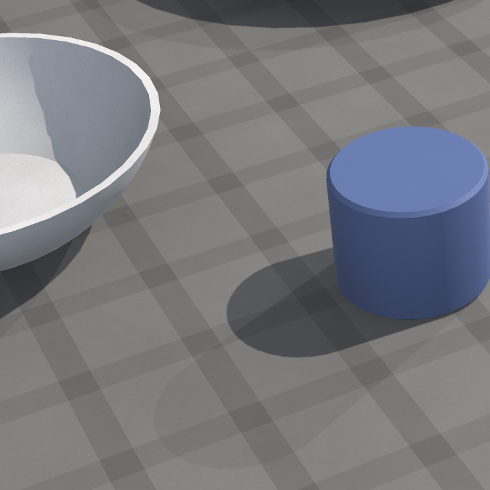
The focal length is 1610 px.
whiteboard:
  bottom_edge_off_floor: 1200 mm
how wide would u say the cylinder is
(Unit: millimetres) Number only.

48

